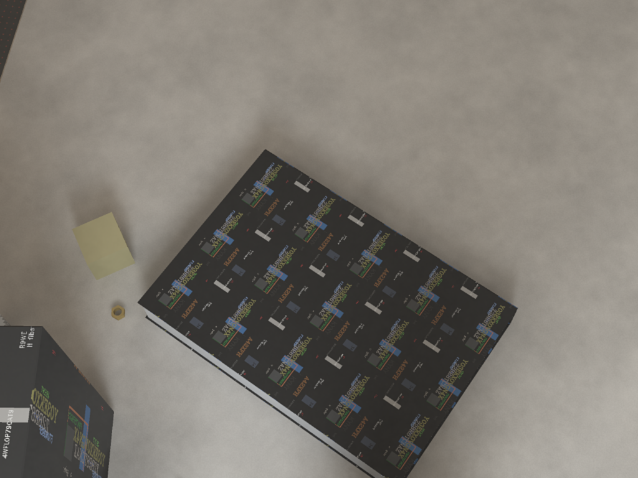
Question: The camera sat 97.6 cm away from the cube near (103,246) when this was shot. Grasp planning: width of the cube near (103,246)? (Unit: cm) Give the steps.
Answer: Depth = 97.6 cm (your figure)
Opposite edges: (82, 255), (123, 237)
Size in the image = √((123 - 82)² + (255 - 237)²) = 45 px
Focal length ≈ 1000 px
True size = depth × size in the image / focal length = 97.6 × 45 / 1000 = 4.4 cm
